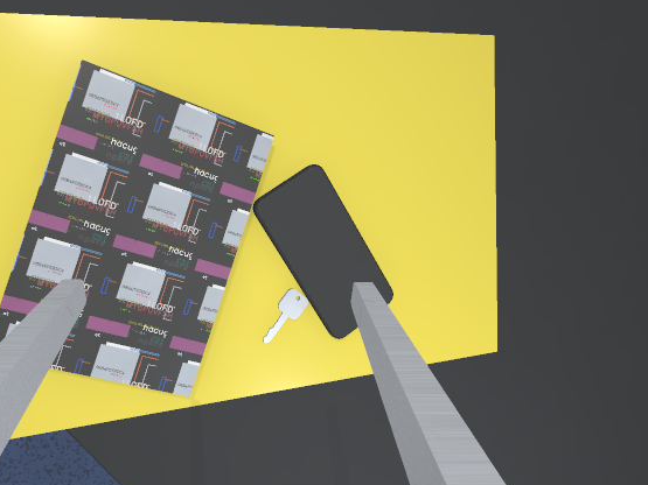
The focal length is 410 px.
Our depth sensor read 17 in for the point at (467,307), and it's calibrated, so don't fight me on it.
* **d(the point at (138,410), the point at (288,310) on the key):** 5.7 in
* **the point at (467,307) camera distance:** 17 in
